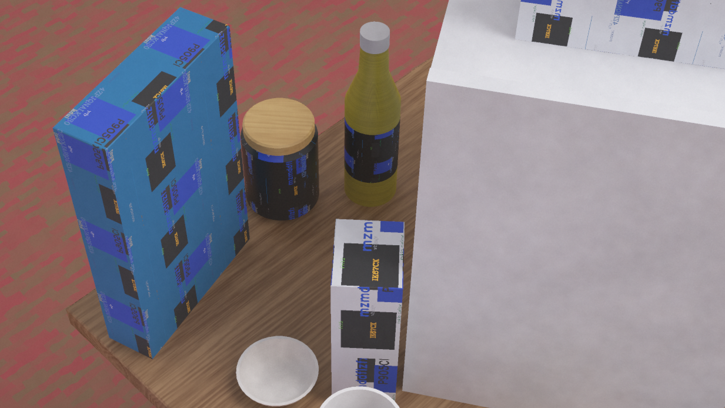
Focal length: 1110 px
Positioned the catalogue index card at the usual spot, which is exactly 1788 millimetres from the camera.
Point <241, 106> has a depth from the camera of 2698 millimetres.
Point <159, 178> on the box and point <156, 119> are 66 millimetres apart.
